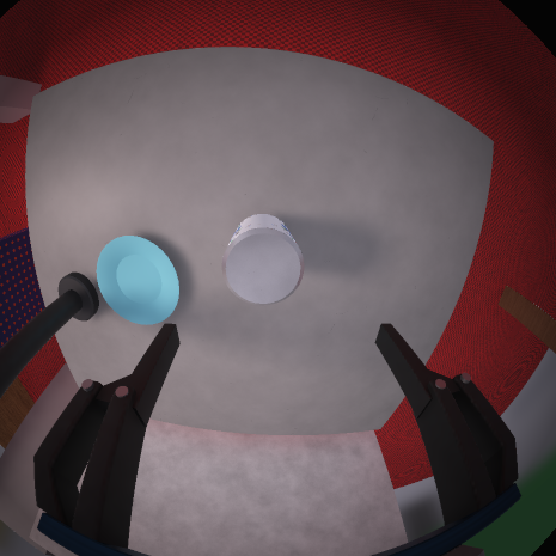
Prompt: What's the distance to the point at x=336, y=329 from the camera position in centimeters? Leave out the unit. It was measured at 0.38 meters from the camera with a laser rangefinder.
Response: 38

